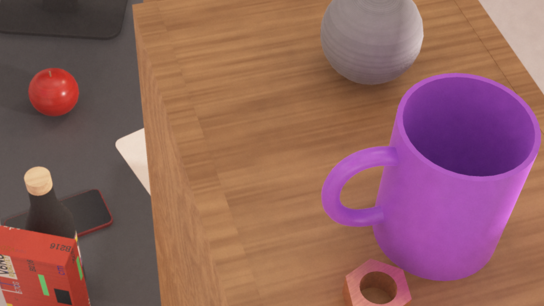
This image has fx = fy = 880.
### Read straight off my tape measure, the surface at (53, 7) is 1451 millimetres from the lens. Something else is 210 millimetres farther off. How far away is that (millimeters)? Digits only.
1661

